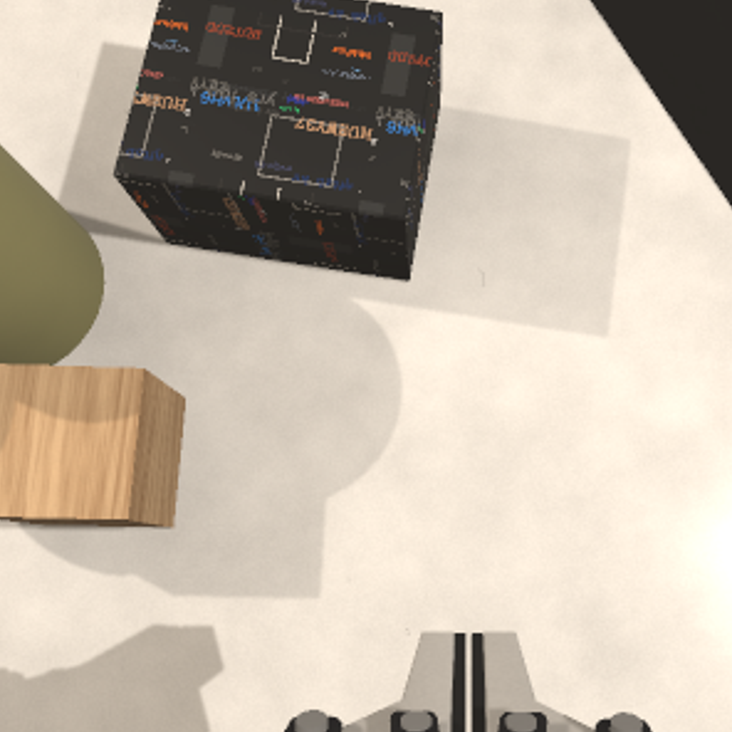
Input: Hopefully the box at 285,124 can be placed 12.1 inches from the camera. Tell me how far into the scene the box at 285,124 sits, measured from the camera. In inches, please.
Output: 10 inches
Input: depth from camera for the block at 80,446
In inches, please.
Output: 9.7 inches
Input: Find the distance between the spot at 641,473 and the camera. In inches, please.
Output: 10.8 inches
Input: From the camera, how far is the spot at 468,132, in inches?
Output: 12.1 inches
